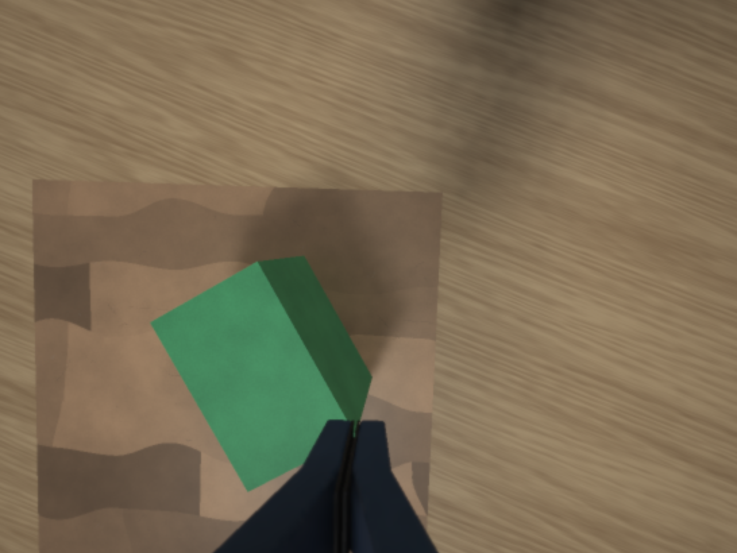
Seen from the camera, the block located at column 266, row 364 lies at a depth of 7.8 inches.
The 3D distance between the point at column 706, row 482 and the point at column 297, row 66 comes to 15 inches.
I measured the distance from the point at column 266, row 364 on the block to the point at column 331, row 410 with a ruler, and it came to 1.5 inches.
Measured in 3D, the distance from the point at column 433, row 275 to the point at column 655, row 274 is 5.7 inches.
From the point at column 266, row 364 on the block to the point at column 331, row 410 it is 1.5 inches.
